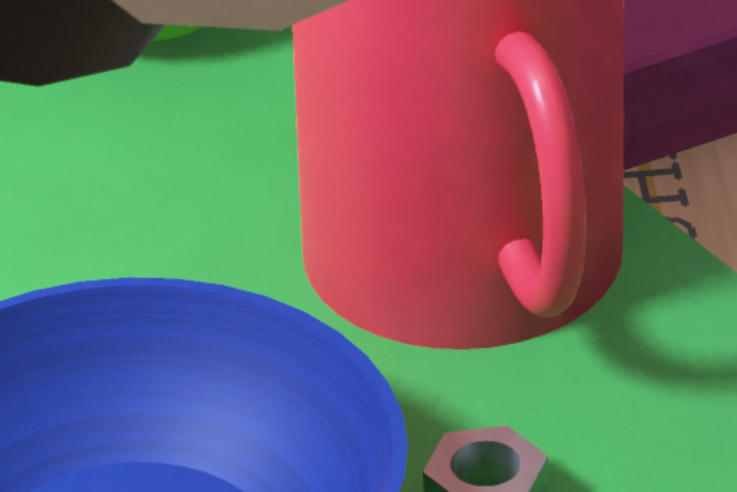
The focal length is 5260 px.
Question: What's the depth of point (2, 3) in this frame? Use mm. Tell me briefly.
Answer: The range from the camera to point (2, 3) is 703 millimetres.

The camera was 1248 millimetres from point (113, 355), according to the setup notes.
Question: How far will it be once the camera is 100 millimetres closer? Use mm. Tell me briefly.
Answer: Going by the figure you gave, it's 1148 millimetres.

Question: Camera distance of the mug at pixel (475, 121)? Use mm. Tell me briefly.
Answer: The range from the camera to the mug at pixel (475, 121) is 1238 millimetres.

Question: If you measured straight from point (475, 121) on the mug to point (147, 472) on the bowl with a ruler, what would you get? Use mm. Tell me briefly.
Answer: From point (475, 121) on the mug to point (147, 472) on the bowl it is 113 millimetres.

